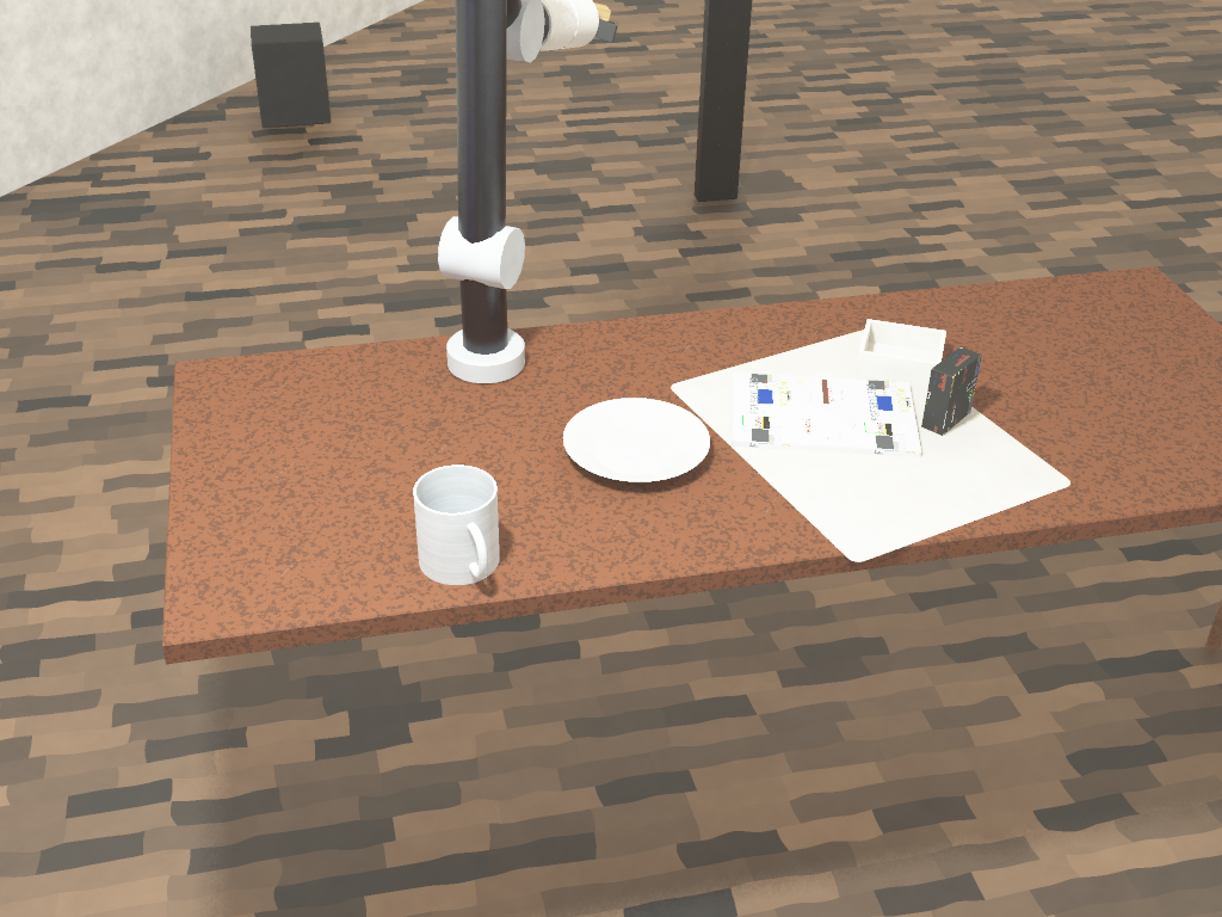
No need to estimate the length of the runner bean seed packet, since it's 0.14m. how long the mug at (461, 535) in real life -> ~0.13m
